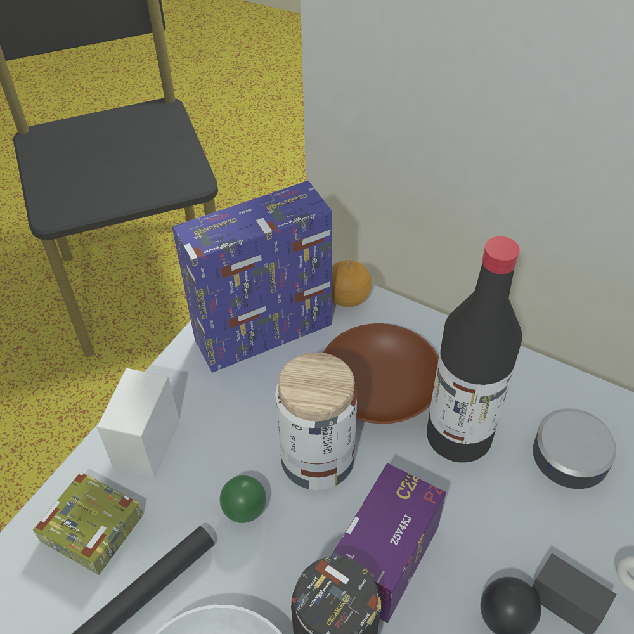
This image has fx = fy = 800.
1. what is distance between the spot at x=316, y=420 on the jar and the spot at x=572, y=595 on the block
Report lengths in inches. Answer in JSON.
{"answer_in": 11.6}
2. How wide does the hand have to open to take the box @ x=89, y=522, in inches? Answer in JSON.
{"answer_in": 3.3}
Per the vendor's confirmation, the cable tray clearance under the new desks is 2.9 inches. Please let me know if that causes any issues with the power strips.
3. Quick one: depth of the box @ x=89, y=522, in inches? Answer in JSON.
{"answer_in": 32.8}
